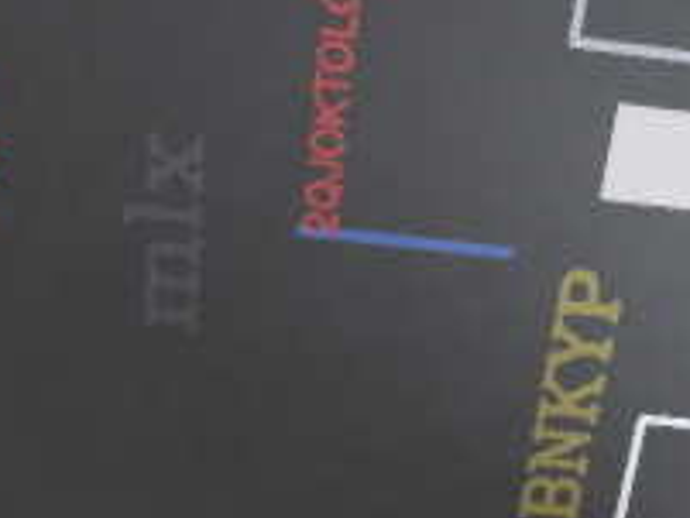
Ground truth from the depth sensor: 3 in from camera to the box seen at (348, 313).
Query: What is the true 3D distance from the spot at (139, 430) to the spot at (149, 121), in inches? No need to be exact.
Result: 1 in
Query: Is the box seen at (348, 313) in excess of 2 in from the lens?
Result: yes
